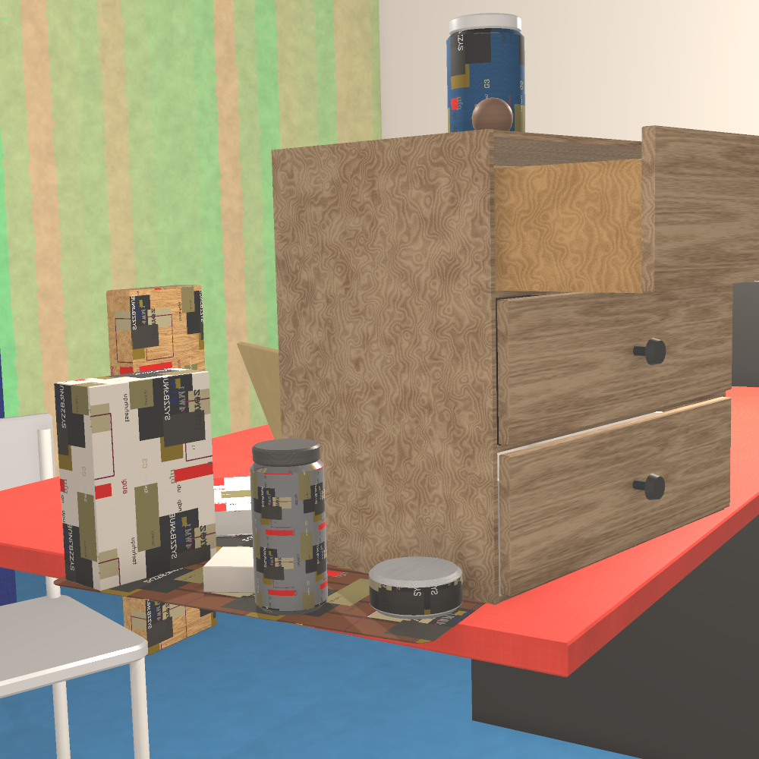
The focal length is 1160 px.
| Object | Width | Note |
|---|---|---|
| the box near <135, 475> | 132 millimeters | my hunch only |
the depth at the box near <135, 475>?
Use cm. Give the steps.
True span ≈ 15.7 cm
Opposite edges: (60, 484), (213, 474)
Span in pixels = √((213 − 60)² + (484 − 474)²) = 153 px
Distance from the camera = focal length × true span / span in pixels = 1160 × 15.7 / 153 = 119.0 cm
